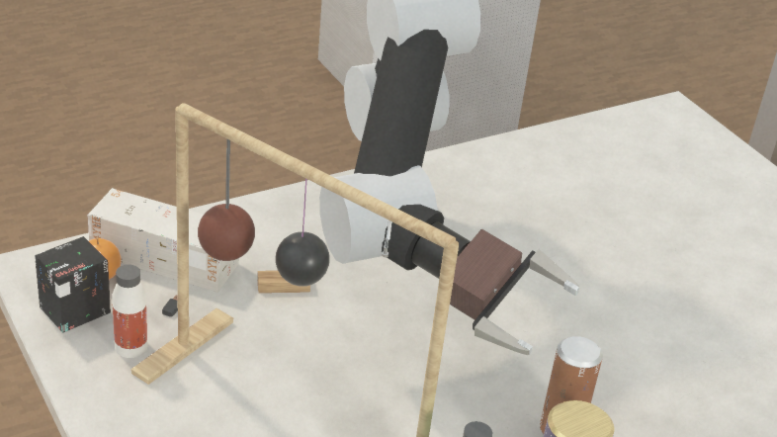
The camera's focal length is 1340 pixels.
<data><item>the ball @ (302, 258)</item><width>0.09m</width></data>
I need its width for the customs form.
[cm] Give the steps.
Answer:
Physical size = 9.0 cm (your figure)
So the width is 9.0 cm.
